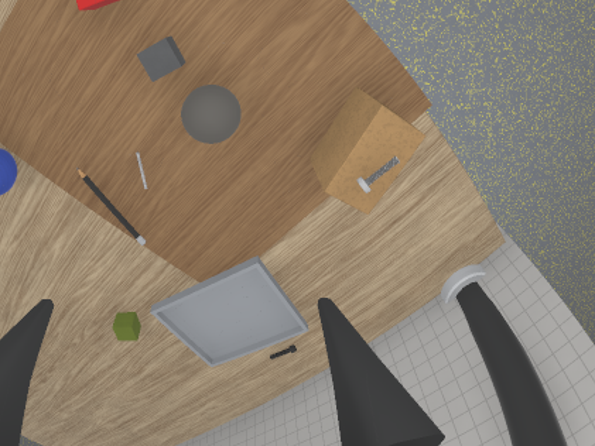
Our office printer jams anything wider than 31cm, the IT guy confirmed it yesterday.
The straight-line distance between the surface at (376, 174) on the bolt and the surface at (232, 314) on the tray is 30.3cm.
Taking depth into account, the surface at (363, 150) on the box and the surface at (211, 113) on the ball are 13.6cm apart.
